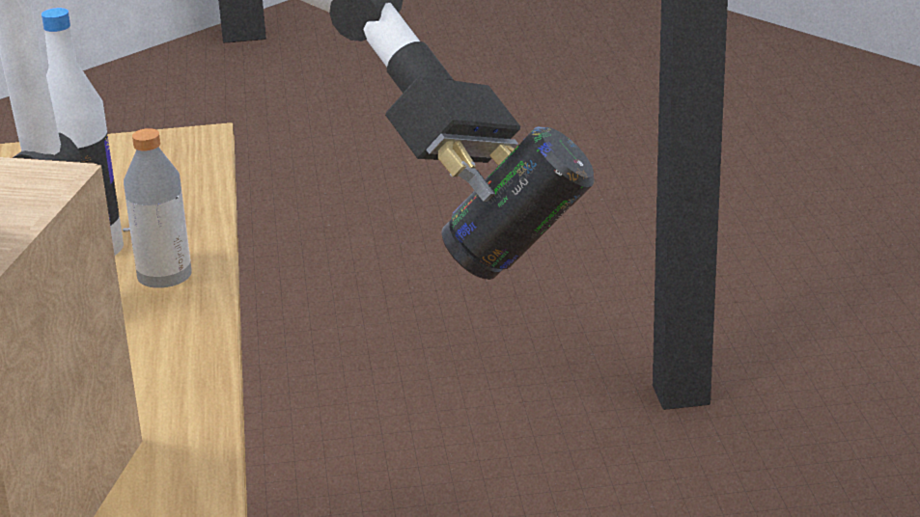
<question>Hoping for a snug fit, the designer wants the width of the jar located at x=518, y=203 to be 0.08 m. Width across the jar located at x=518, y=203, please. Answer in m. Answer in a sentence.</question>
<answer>Width-wise, the jar located at x=518, y=203 comes in at 0.07 m.</answer>
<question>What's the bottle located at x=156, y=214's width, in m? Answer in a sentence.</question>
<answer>In reality, the bottle located at x=156, y=214 is 0.06 m wide.</answer>
